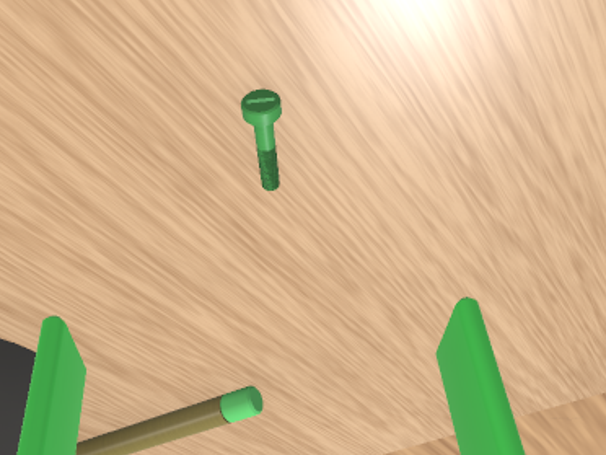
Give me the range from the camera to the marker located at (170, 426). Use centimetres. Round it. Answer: 28
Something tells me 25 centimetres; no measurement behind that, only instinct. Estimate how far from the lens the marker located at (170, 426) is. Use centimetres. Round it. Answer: 28
